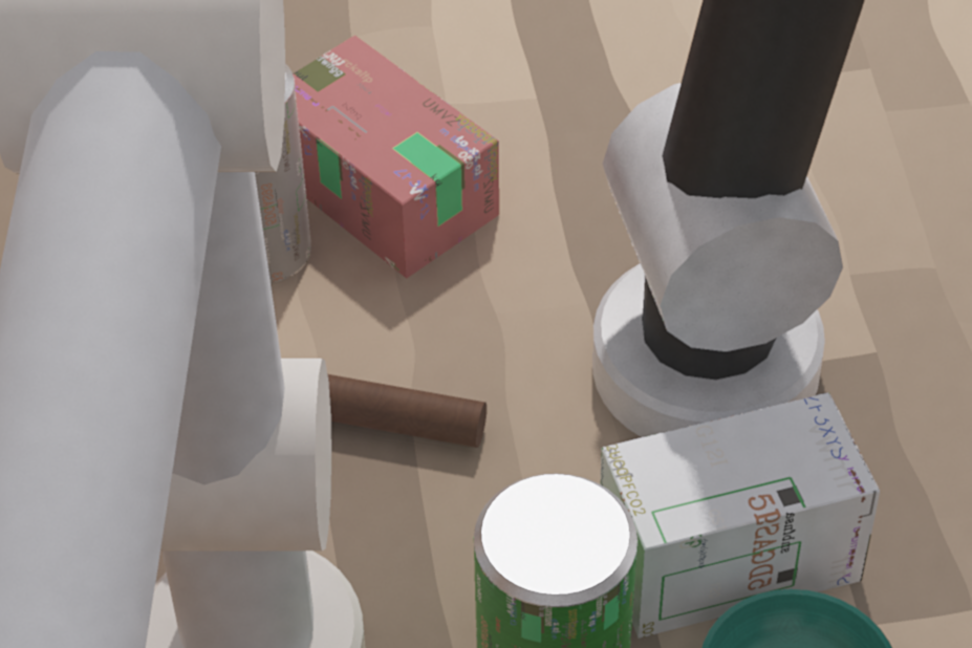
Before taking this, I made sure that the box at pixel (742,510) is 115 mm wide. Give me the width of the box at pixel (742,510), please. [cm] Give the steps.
Actual size ≈ 11.5 cm (from the question)
Answer: 11.5 cm
